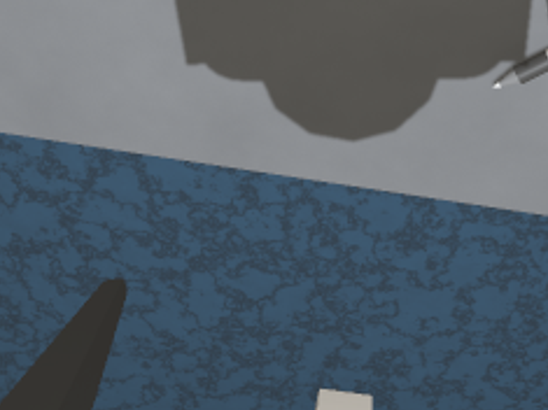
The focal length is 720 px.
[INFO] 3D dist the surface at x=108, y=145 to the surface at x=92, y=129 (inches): 0.6
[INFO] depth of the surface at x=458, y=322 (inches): 75.8
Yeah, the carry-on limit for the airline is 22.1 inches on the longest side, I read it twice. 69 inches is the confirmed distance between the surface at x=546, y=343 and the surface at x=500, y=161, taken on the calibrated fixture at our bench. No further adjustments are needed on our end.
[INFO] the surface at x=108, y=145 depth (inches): 18.2
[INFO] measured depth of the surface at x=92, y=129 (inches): 17.9
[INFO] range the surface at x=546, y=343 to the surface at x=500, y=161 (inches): 69
